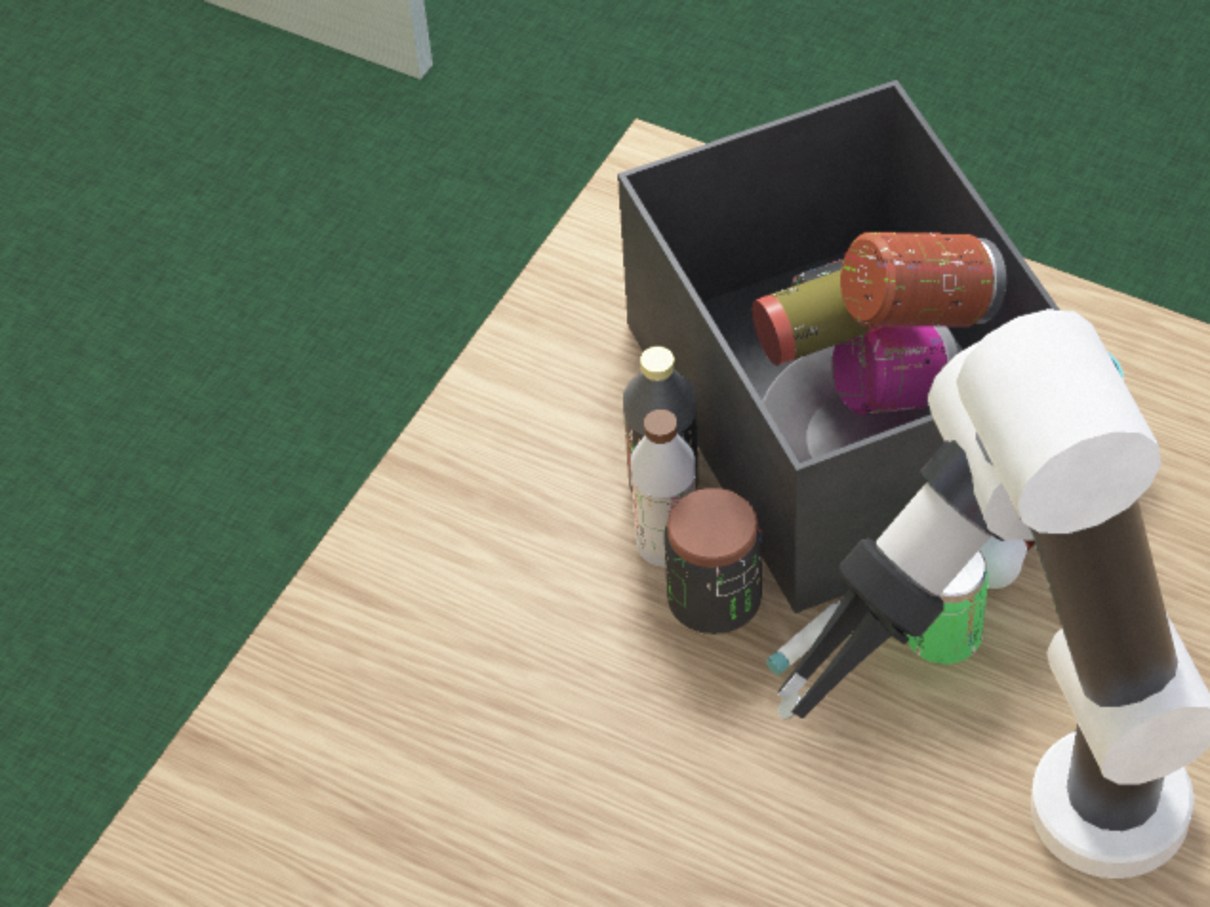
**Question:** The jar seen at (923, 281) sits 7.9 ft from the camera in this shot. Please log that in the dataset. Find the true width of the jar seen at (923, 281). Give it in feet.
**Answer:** 0.3 ft

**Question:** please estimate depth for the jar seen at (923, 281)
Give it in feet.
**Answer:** 7.9 ft

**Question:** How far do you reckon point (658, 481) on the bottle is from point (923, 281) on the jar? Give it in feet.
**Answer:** 1 ft

